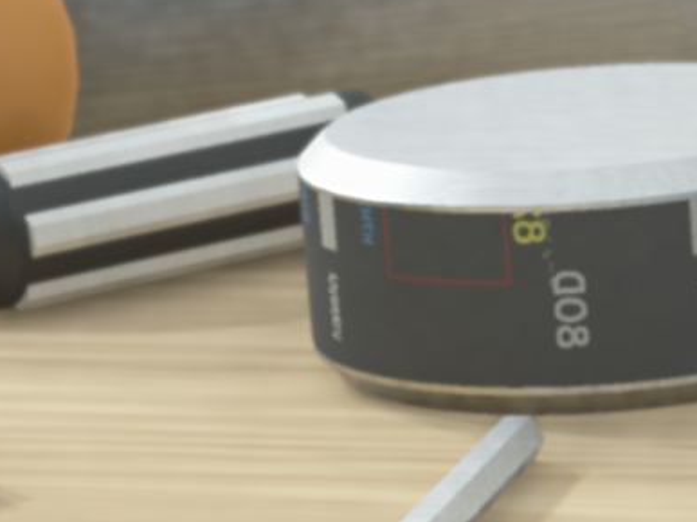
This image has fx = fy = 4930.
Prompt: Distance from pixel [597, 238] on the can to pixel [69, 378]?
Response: approximately 3.8 inches

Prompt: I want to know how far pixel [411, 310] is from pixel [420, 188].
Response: approximately 0.7 inches

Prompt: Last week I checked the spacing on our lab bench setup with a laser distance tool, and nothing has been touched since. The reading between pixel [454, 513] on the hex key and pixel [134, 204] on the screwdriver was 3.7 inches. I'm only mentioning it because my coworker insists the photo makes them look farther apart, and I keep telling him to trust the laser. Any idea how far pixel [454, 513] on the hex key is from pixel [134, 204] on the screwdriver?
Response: 3.7 inches

